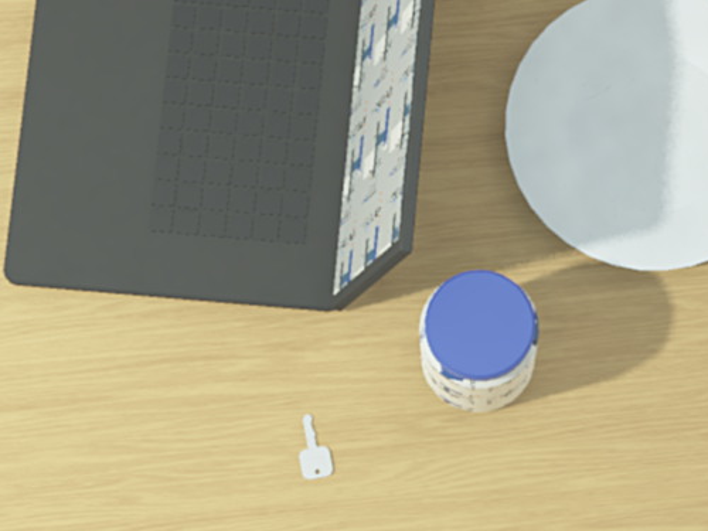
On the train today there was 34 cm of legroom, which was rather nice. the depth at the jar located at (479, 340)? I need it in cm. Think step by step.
Actual size ~ 7.7 cm
Endpoints: (421, 341), (537, 341)
Size in the image = 537 - 421 = 116 px
Focal length ~ 2670 px
Distance from the camera = focal length * actual size / size in the image = 2670 * 7.7 / 116 = 177.2 cm
